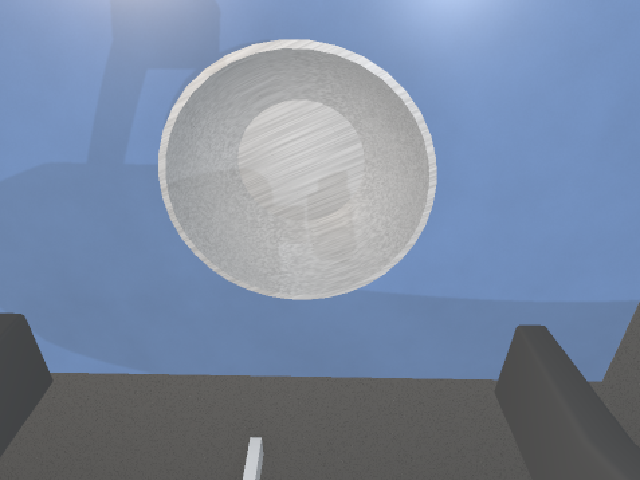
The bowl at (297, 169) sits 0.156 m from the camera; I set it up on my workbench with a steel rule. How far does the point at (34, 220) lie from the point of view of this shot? 0.173 m
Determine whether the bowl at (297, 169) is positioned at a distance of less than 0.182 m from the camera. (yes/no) yes
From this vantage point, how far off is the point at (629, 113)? 0.147 m
